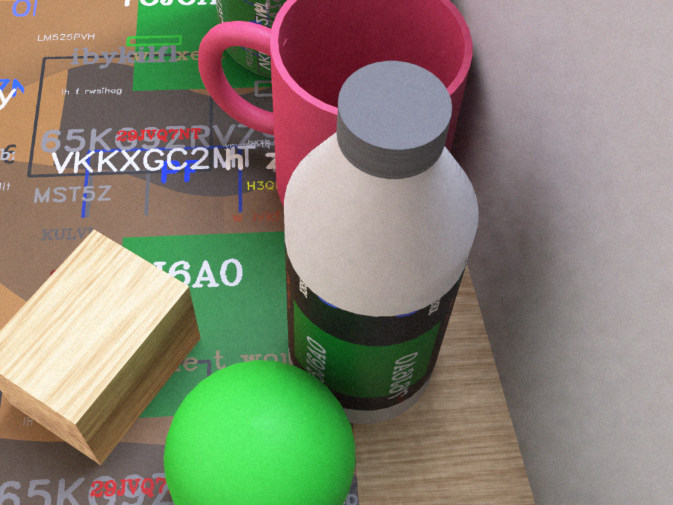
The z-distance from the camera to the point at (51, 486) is 34.3 centimetres.
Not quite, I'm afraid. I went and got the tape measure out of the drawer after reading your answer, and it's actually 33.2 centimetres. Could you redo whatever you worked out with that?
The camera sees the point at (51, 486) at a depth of 33.2 centimetres.
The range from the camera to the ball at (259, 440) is 27.7 centimetres.
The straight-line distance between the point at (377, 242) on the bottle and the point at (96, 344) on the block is 12.1 centimetres.
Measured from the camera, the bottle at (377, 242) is 24.7 centimetres away.
